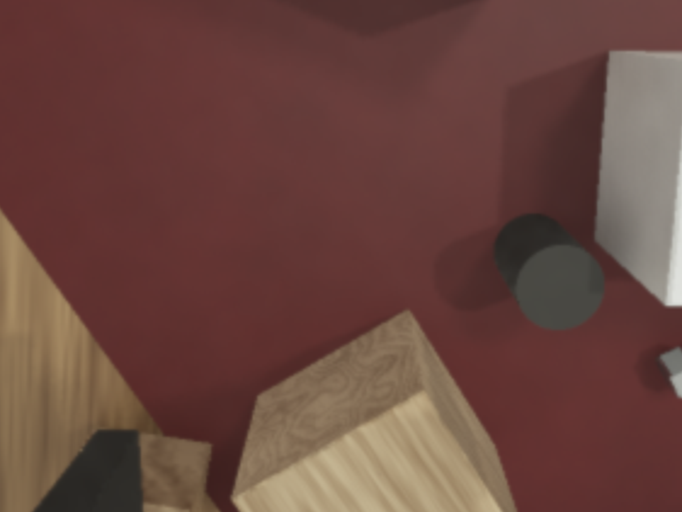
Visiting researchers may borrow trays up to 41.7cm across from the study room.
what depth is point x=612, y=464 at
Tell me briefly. Looks like 23.9cm.
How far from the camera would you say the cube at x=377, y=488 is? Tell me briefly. Somewhere near 18.4cm.
